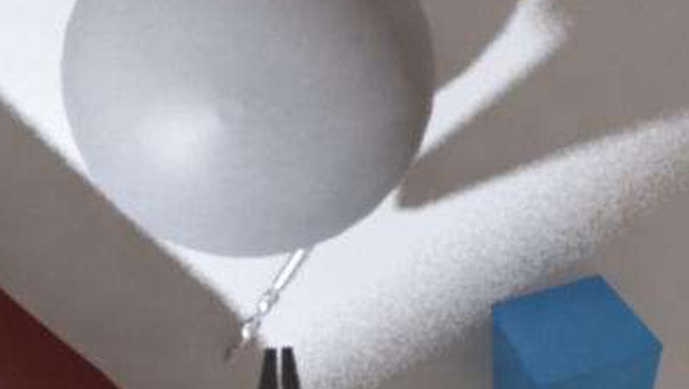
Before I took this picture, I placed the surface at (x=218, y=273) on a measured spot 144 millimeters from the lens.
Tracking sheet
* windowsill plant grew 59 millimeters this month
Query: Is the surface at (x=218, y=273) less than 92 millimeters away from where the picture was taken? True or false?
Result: false
